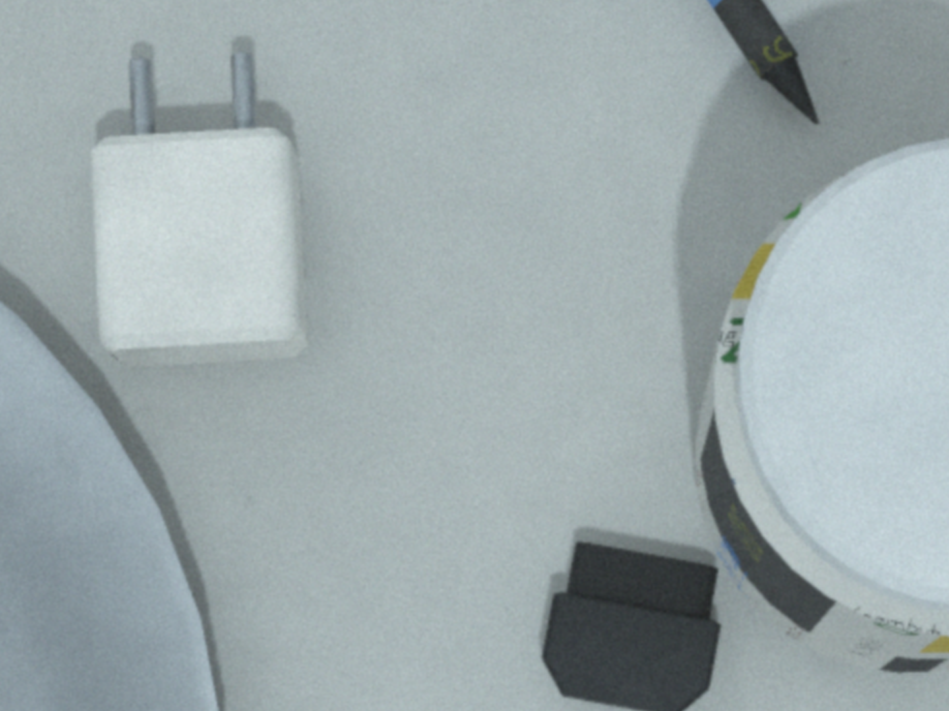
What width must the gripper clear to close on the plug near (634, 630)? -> 3.1 centimetres
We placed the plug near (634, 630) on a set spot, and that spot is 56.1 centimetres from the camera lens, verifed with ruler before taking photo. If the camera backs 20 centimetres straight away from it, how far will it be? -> 76.1 centimetres
